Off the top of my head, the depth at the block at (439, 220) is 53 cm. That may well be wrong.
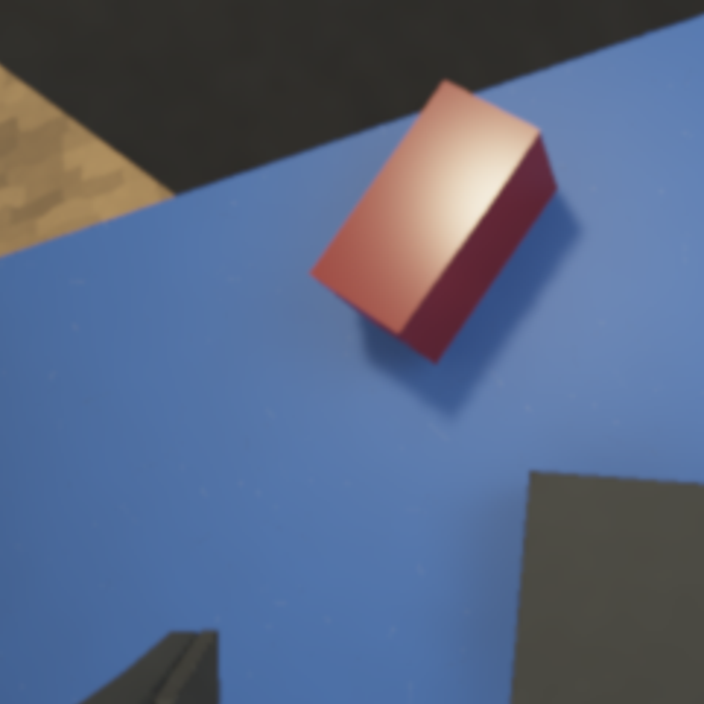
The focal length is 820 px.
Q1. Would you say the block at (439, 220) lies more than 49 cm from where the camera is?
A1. no

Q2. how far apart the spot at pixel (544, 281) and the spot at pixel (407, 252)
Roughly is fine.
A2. 9 cm

